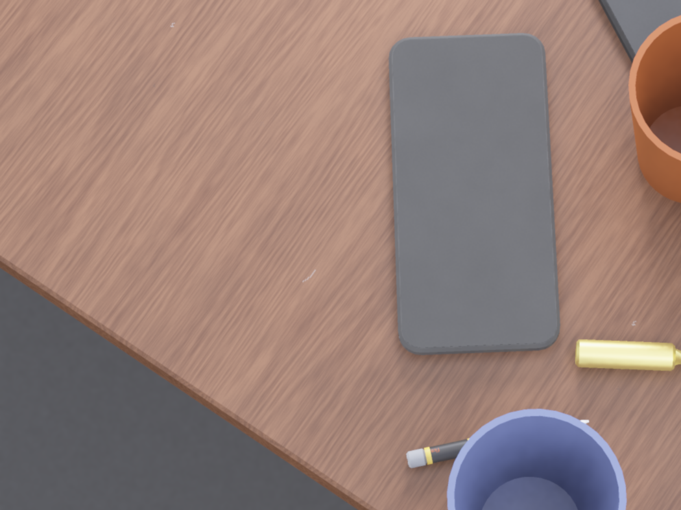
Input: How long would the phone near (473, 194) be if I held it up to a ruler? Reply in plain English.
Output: The true length of the phone near (473, 194), not its pixel size, is 158 millimeters.
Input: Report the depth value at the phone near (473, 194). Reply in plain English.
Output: The depth of the phone near (473, 194) is 1061 millimeters.
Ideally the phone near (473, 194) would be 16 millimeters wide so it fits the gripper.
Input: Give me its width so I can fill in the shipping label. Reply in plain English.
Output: Edge to edge, the phone near (473, 194) spans 76 millimeters.
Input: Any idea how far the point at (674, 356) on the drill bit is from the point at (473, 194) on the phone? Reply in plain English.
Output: The distance from the point at (674, 356) on the drill bit to the point at (473, 194) on the phone is 123 millimeters.
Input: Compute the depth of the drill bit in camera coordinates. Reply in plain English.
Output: The camera depth at the drill bit is 1036 millimeters.
